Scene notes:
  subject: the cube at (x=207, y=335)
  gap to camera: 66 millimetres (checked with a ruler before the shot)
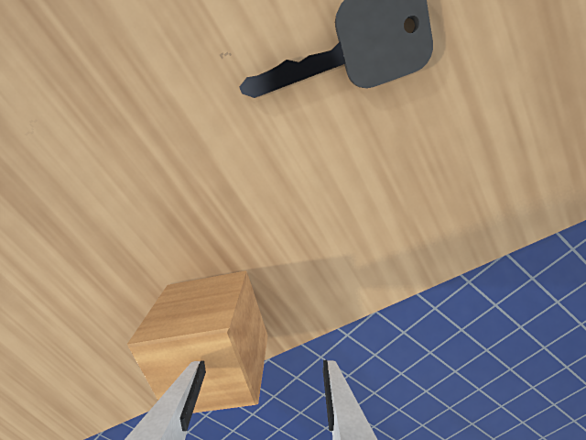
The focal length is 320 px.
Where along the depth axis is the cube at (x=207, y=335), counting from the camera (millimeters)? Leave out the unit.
66
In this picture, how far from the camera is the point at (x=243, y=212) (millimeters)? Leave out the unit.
80
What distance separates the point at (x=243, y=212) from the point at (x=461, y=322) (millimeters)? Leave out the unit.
71
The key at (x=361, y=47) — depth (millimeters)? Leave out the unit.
62
